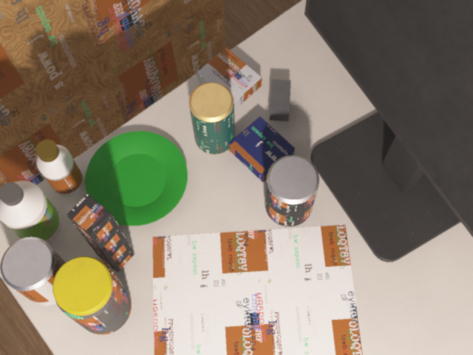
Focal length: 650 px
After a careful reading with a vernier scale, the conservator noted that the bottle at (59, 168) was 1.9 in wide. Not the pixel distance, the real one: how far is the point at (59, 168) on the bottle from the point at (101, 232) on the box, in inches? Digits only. 6.5
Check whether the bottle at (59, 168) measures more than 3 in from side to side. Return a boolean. false
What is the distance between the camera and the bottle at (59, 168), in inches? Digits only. 37.7
